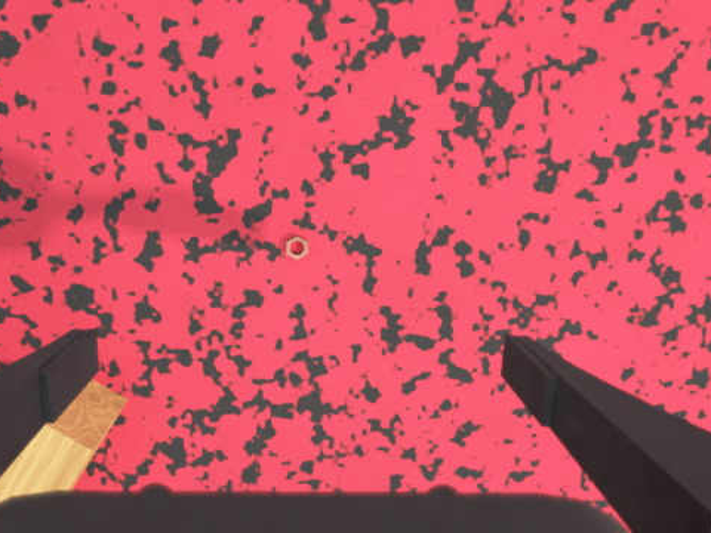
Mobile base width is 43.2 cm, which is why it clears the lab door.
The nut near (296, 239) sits 25.4 cm from the camera.
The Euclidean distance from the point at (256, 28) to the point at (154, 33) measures 4.4 cm.
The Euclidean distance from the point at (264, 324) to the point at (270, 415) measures 4.7 cm.
